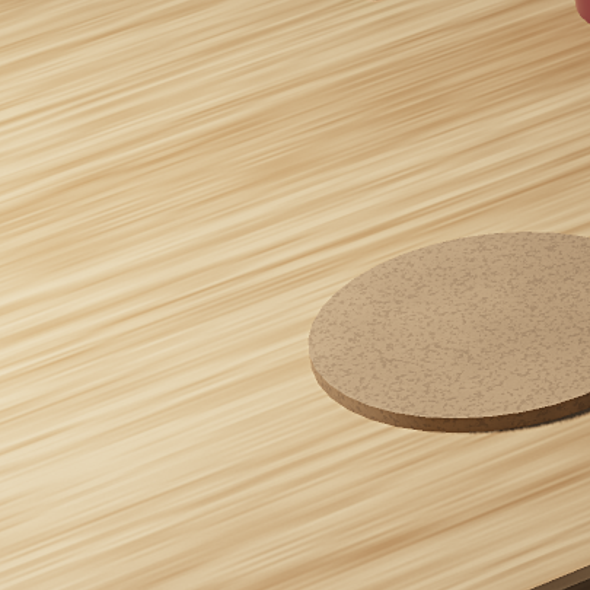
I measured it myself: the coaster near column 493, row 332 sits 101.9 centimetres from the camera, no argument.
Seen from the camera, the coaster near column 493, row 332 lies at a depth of 101.9 centimetres.
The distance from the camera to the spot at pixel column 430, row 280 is 104.6 centimetres.
